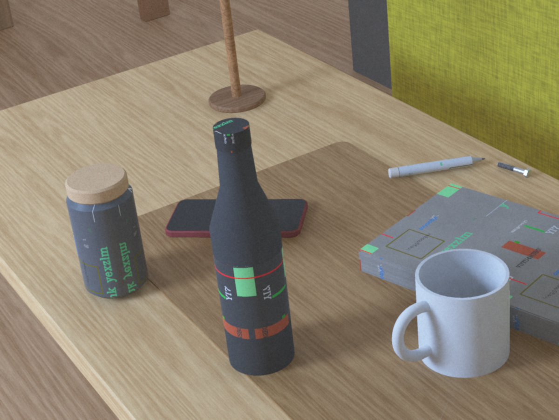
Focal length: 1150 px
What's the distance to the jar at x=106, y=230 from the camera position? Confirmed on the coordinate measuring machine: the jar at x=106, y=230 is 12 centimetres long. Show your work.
Physical size = 12.0 cm (as stated)
Edges: (92, 165), (121, 296)
Size in the image = √((121 − 92)² + (296 − 165)²) = 134 px
Distance from the camera = focal length × physical size / size in the image = 1150 × 12.0 / 134 = 103.0 cm
